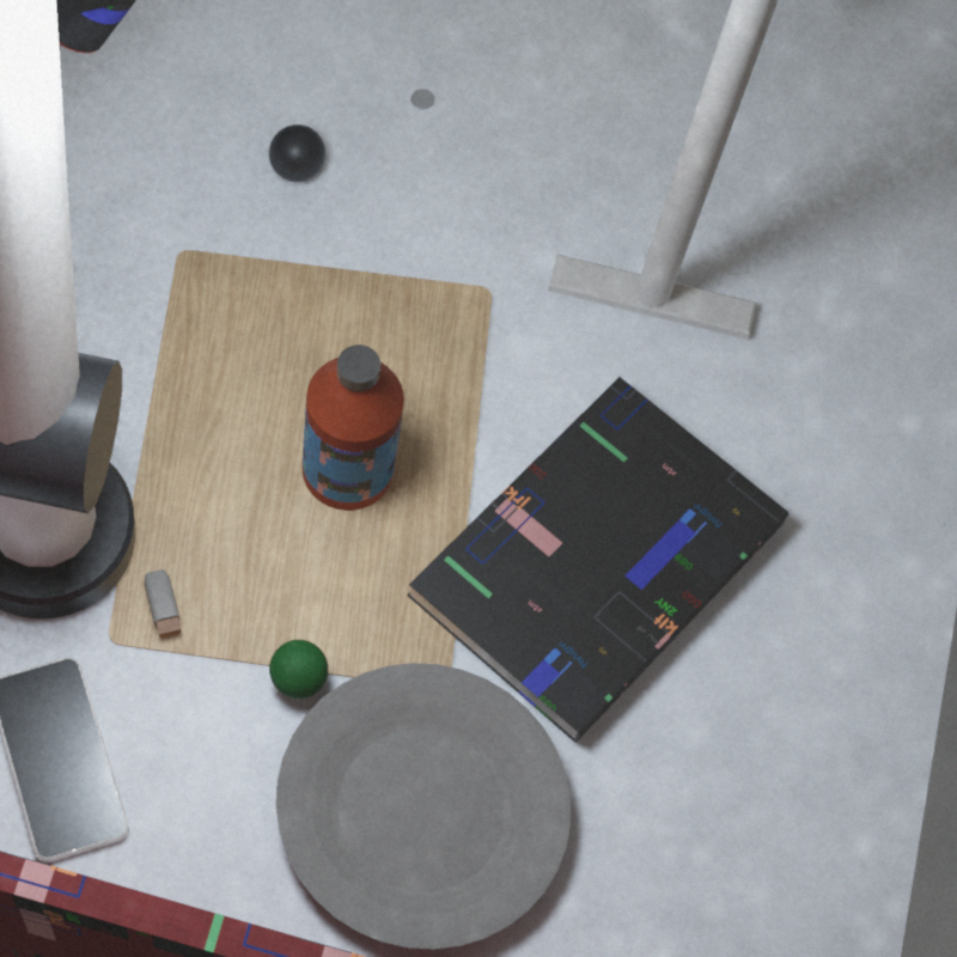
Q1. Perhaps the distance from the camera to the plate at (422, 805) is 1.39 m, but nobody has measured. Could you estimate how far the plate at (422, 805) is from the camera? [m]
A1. 1.53 m

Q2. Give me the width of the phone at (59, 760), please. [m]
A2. 0.07 m

